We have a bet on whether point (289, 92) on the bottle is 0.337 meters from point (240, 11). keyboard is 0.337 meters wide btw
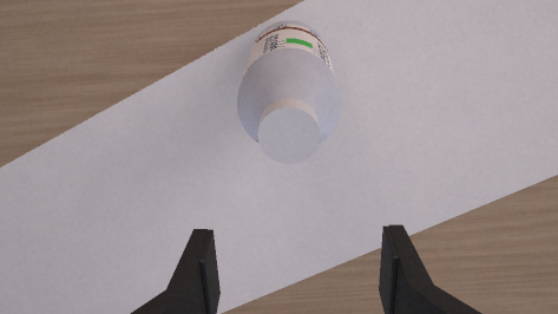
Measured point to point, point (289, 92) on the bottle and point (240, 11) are 0.13 meters apart.
